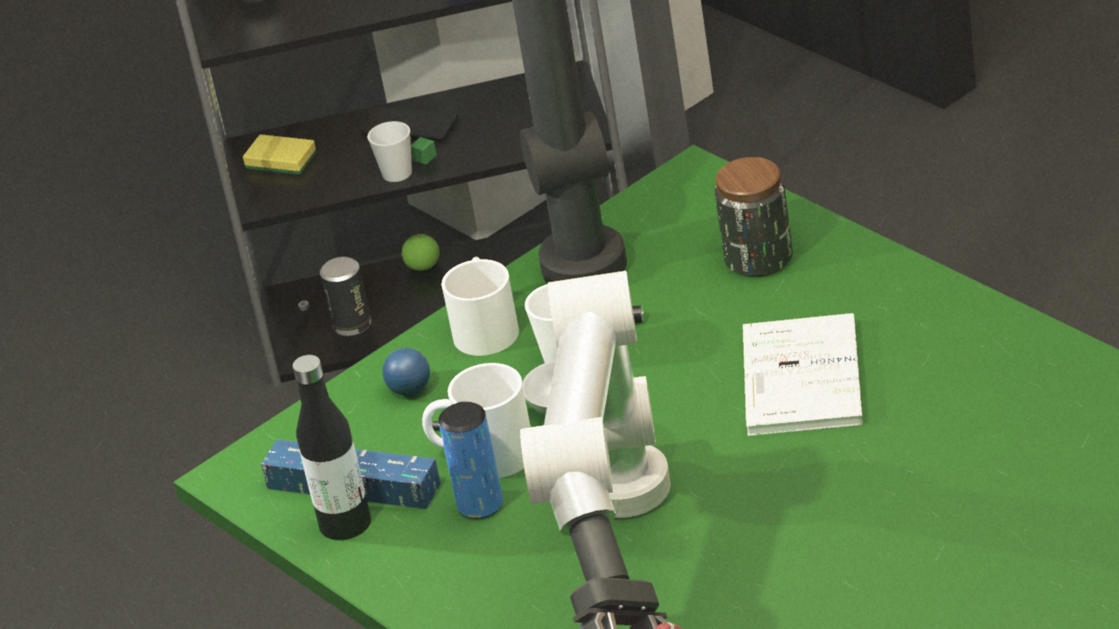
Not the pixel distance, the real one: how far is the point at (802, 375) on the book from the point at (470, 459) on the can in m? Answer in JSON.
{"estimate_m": 0.42}
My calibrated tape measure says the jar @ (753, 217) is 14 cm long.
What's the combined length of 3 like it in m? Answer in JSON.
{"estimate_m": 0.42}
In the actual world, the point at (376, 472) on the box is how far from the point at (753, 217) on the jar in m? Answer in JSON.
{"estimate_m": 0.55}
